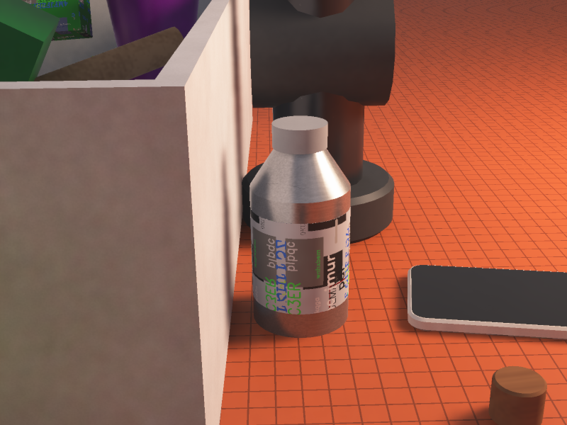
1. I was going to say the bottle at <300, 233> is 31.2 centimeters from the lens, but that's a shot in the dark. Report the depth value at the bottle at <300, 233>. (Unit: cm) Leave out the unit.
39.6
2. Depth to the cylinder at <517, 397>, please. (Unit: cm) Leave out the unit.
33.4
